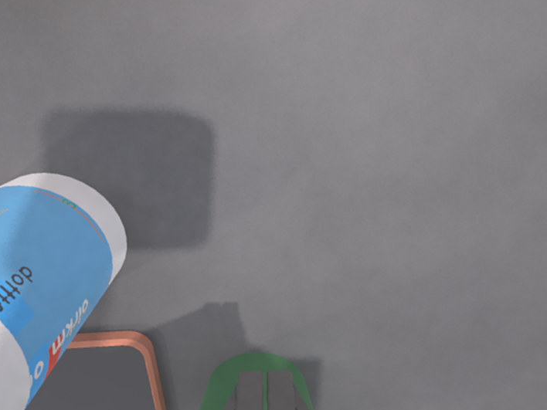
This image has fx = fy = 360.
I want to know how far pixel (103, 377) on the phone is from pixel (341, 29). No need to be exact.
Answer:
~0.17m
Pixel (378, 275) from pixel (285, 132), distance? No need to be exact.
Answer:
~0.07m
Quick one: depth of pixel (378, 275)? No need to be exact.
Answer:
~0.15m
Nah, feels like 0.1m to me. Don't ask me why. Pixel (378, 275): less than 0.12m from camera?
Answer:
no
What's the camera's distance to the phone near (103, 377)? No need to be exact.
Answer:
~0.16m
